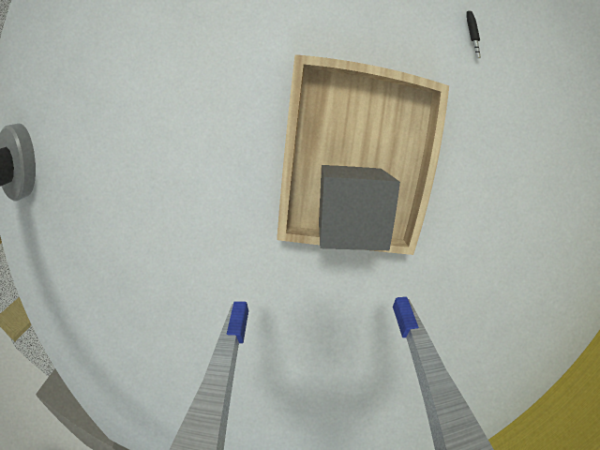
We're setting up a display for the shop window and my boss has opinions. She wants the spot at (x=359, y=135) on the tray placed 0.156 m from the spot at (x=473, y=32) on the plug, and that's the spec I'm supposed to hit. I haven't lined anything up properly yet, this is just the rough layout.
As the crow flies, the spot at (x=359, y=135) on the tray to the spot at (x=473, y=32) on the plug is 0.119 m.
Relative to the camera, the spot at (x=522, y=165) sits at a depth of 0.153 m.
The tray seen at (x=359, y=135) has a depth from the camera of 0.154 m.
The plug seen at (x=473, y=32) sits 0.114 m from the camera.
